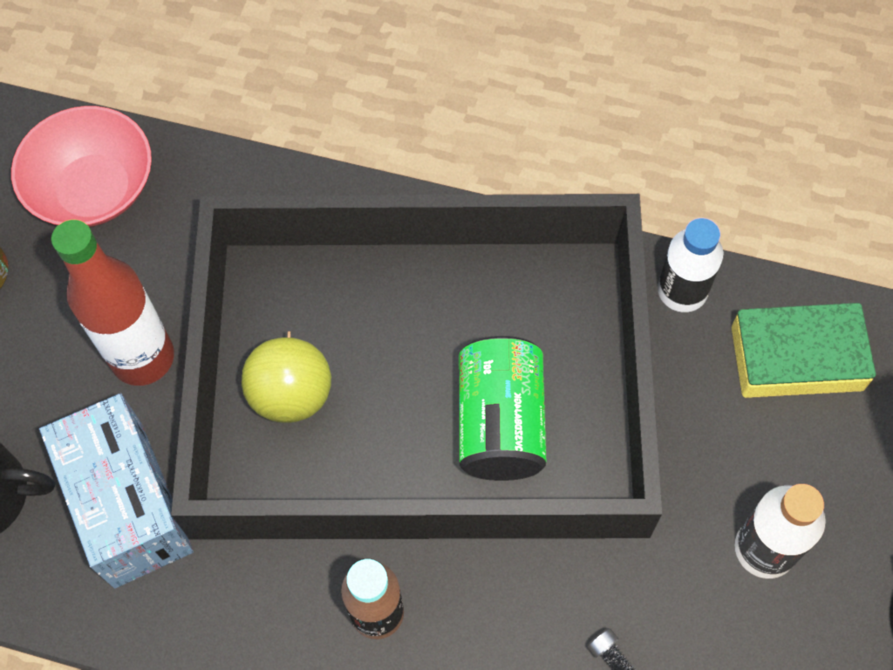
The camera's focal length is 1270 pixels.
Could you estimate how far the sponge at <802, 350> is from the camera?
113.5 centimetres.
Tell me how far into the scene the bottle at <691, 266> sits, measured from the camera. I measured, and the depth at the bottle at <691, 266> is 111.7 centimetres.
111.7 centimetres.
